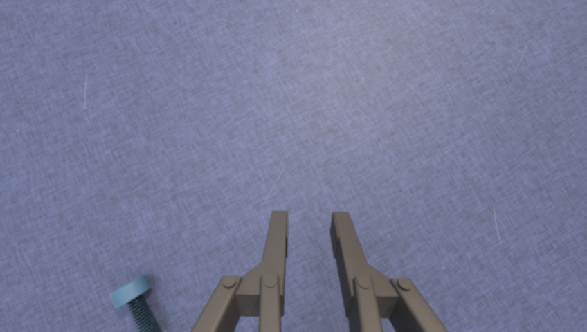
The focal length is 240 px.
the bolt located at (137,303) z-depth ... 21.8 centimeters
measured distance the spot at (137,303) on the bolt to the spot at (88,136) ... 18.1 centimeters
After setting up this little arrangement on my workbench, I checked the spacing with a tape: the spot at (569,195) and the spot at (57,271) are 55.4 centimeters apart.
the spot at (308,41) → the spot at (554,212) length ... 34 centimeters
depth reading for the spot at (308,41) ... 28.4 centimeters
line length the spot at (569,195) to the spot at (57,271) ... 55.4 centimeters
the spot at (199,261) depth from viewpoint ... 24.4 centimeters
